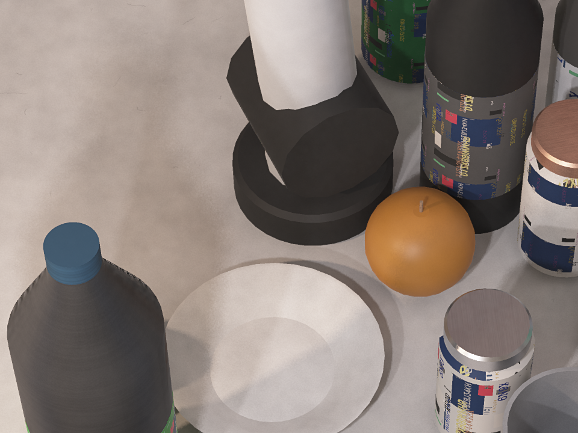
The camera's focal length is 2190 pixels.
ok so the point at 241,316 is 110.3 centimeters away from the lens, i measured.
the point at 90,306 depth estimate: 86.6 centimeters
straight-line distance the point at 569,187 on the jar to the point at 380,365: 12.6 centimeters
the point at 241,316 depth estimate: 110.3 centimeters
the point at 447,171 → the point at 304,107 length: 8.5 centimeters
